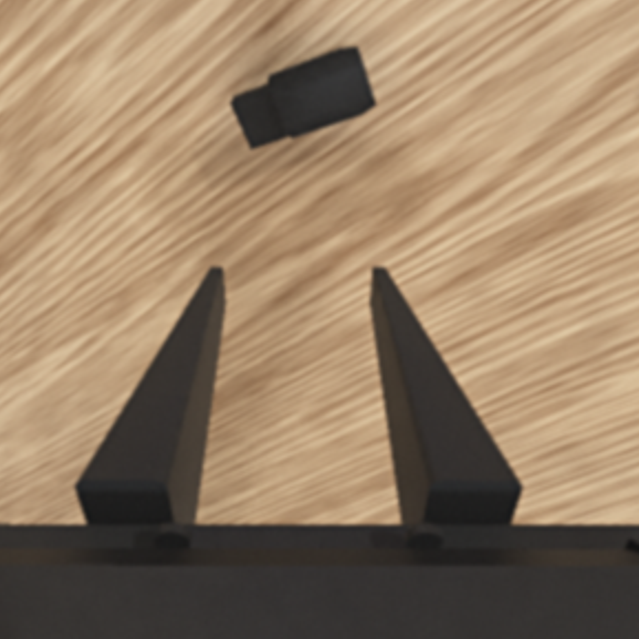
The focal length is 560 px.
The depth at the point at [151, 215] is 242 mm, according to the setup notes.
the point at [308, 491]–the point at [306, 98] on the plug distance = 253 mm.
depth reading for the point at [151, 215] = 242 mm.
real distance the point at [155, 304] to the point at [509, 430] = 200 mm.
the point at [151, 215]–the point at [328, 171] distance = 82 mm.
